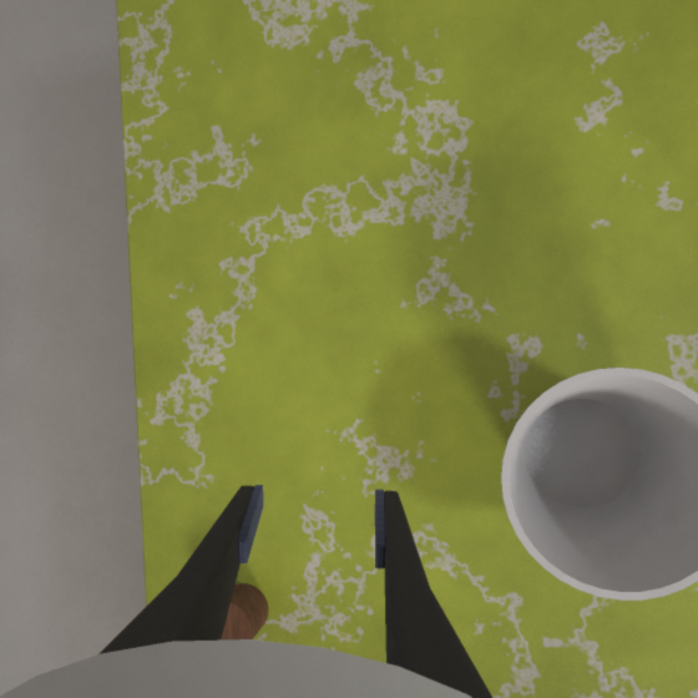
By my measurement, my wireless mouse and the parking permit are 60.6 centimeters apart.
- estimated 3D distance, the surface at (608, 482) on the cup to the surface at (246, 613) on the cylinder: 19.9 centimeters
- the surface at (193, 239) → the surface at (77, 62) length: 119.7 centimeters
